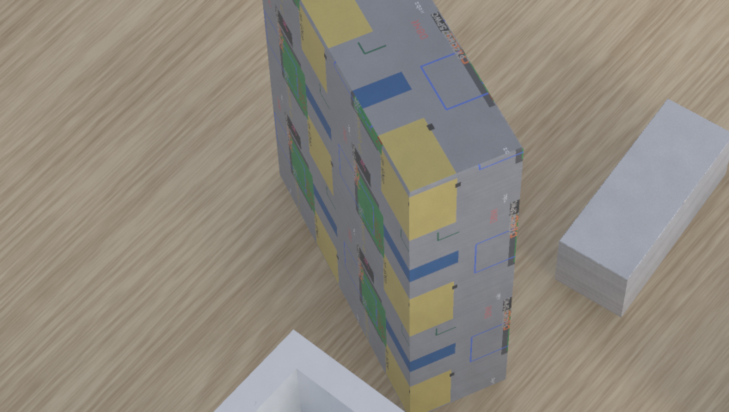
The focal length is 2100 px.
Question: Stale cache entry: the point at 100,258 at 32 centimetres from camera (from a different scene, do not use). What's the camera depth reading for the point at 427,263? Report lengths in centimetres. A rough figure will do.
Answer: Close to 91 centimetres.

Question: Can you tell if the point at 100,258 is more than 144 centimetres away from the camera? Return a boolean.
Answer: False

